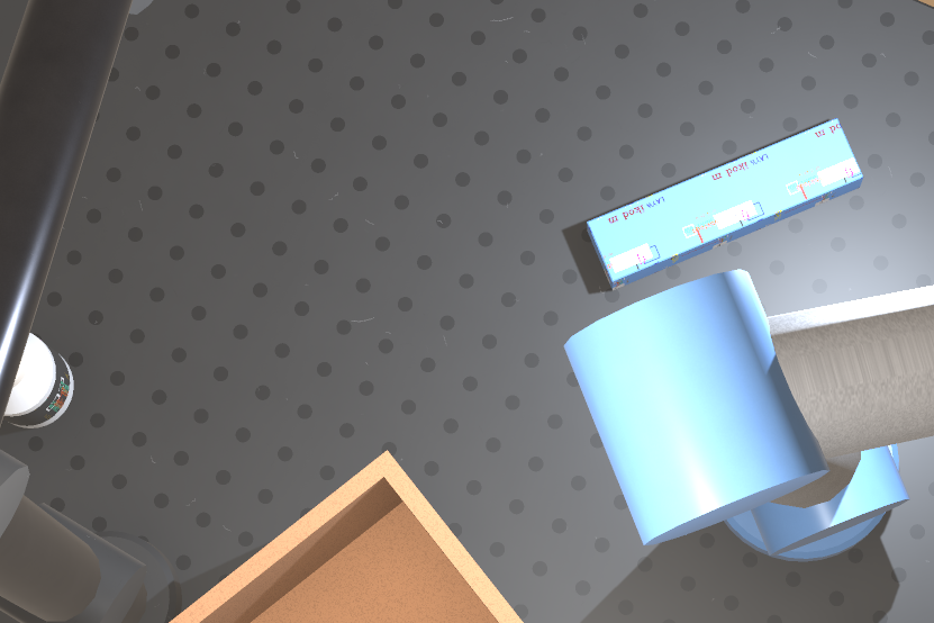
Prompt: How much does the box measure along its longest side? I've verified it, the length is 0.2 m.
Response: 0.2 m.

